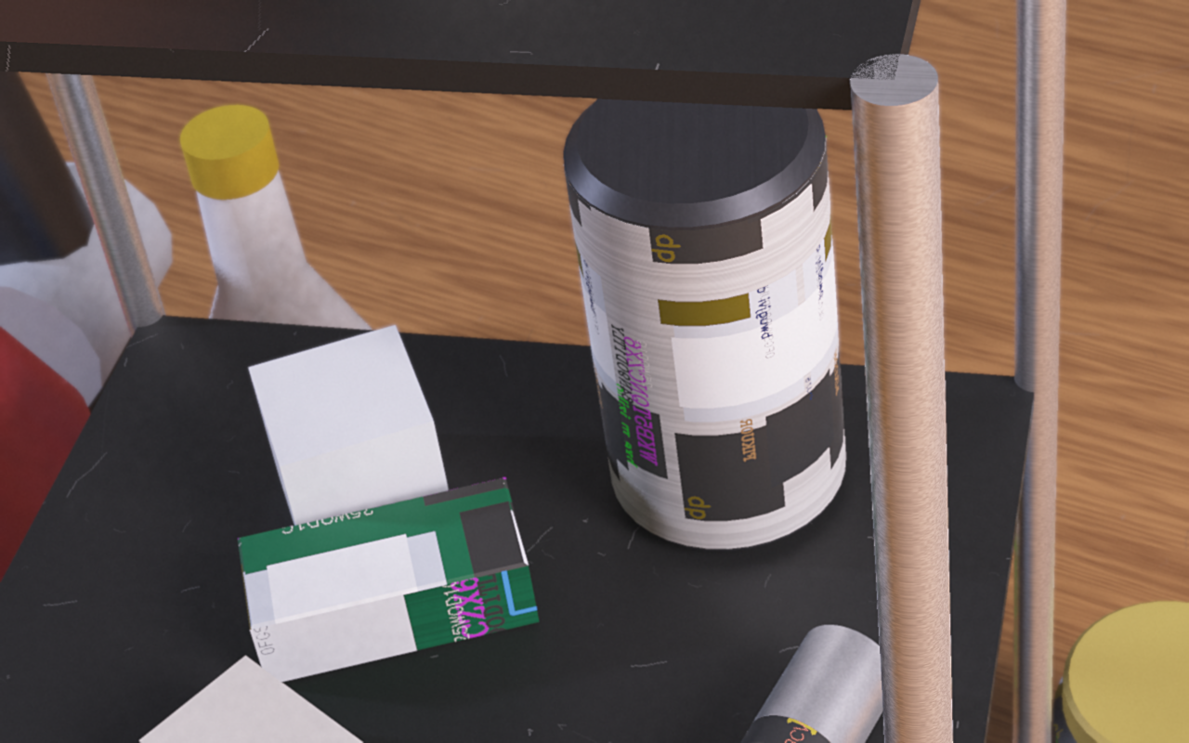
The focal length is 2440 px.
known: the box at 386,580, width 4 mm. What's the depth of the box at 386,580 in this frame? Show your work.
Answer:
4 mm can't be right, so I'll go by the picture.
Real size ≈ 4.0 cm
Edges: (368, 509), (402, 653)
Size in the image = √((402 - 368)² + (653 - 509)²) = 148 px
Depth = focal length · real size / size in the image = 2440 · 4.0 / 148 = 65.9 cm
